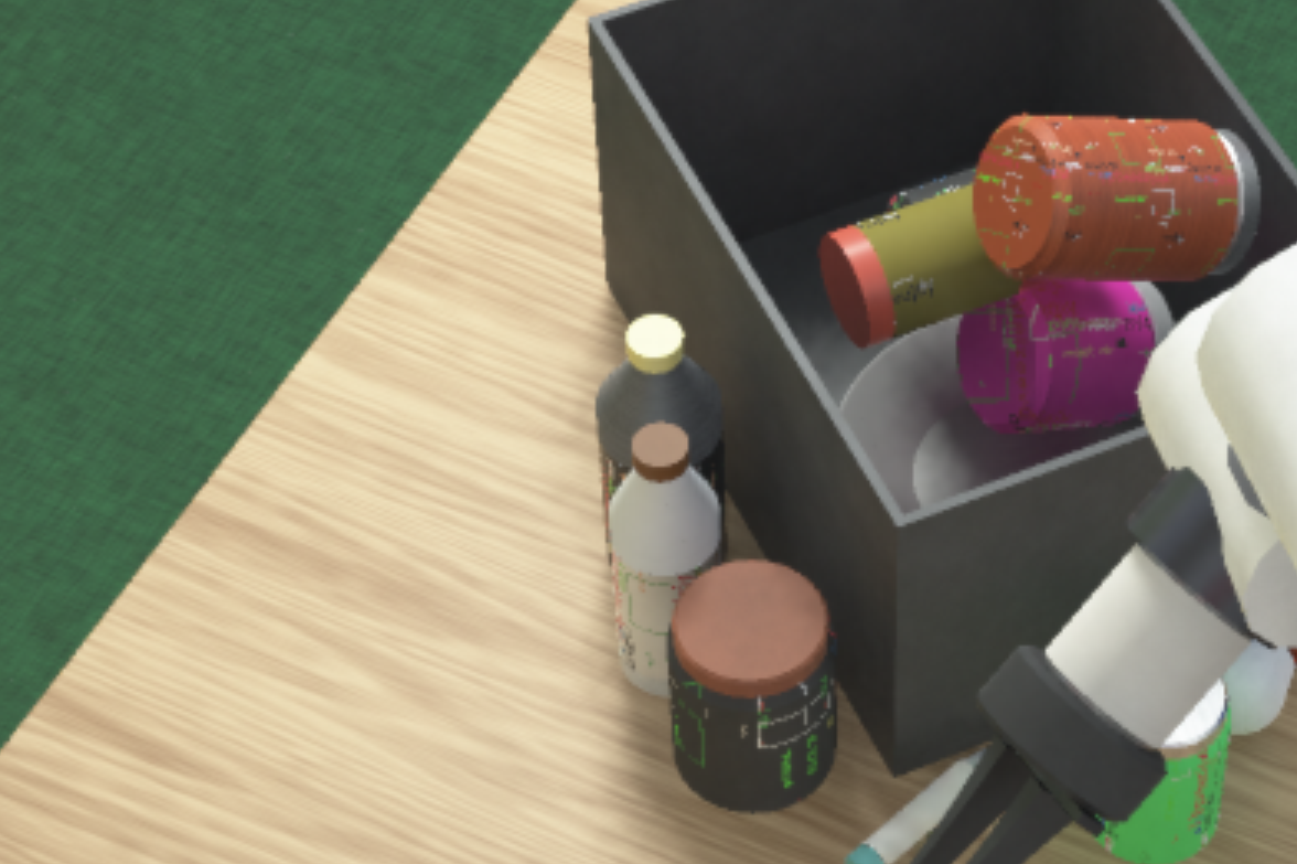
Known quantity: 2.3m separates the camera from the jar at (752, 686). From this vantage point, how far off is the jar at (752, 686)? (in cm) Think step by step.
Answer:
Distance from the camera ≈ 230.0 cm (your figure)
There's nothing to calculate: the depth is 230.0 cm.
